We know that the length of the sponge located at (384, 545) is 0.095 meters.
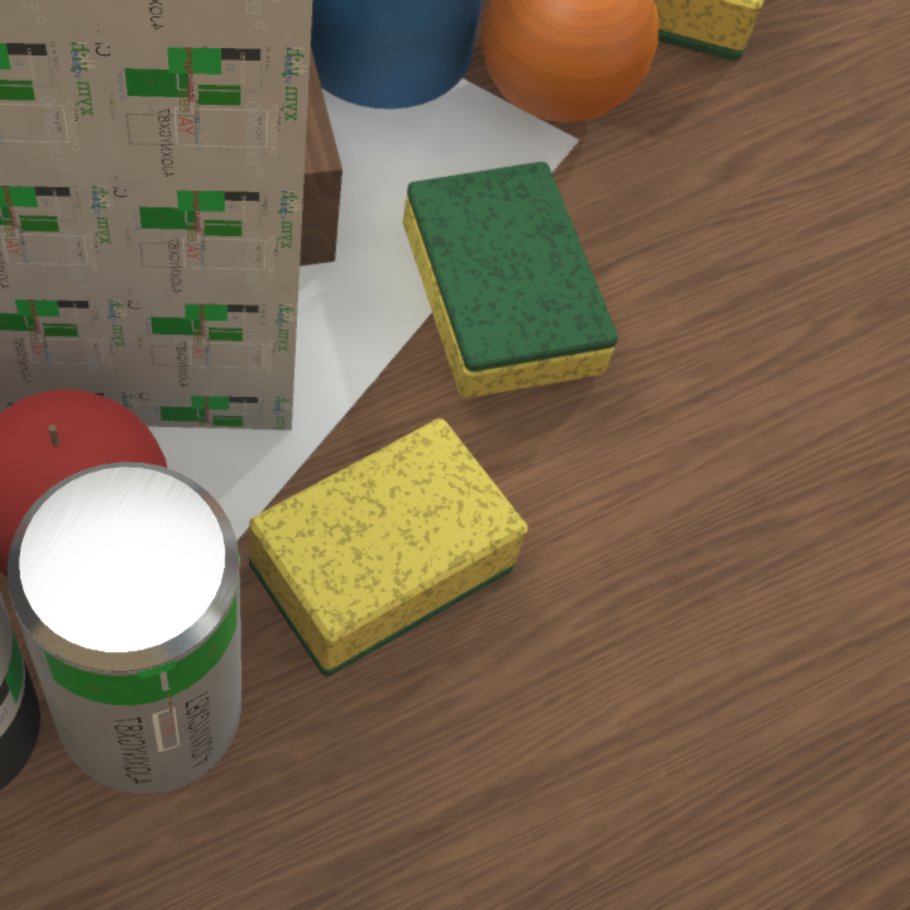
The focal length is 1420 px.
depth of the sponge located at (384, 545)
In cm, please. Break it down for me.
True span ≈ 9.5 cm (as stated)
Opposite edges: (277, 605), (492, 480)
Span in pixels = √((492 - 277)² + (605 - 480)²) = 249 px
Depth = focal length × true span / span in pixels = 1420 × 9.5 / 249 = 54.2 cm
